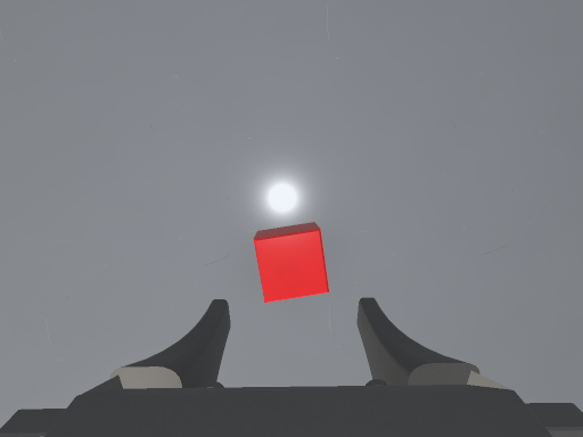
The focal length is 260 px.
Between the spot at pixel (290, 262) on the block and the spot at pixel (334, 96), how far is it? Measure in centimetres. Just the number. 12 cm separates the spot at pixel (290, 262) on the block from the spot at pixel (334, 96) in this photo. 12
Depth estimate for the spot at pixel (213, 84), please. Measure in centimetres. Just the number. 18
